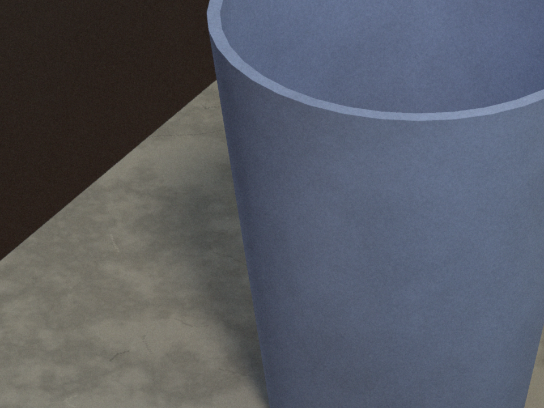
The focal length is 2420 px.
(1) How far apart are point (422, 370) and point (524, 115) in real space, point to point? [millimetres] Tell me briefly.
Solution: approx 74 mm
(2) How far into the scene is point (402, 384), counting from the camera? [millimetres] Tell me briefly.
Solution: Roughly 561 mm from the viewpoint.
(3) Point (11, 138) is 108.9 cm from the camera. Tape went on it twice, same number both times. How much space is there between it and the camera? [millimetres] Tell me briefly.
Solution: I'll go with the given 1089 mm.
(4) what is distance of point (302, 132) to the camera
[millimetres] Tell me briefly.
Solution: The camera is 522 mm from point (302, 132).
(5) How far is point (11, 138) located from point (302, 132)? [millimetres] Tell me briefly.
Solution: Straight line: 581 mm.
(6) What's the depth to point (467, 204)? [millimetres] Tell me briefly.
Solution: 527 mm.
